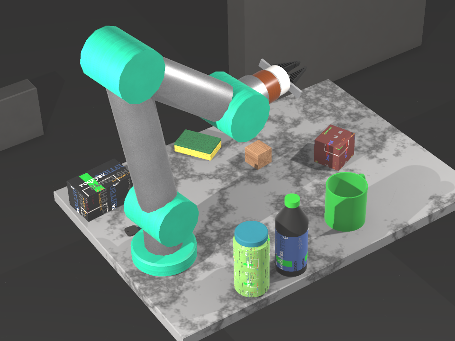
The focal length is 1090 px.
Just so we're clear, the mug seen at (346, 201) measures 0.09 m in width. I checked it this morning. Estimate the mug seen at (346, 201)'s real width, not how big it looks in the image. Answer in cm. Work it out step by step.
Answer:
Real size = 9.0 cm (given)
No estimate is needed, so the answer is 9.0 cm.
